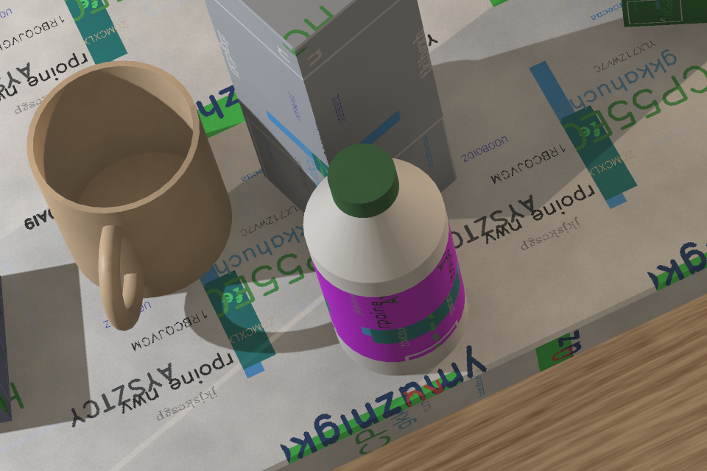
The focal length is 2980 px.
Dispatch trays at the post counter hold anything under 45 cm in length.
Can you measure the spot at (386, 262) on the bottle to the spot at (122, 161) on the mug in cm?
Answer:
~21 cm
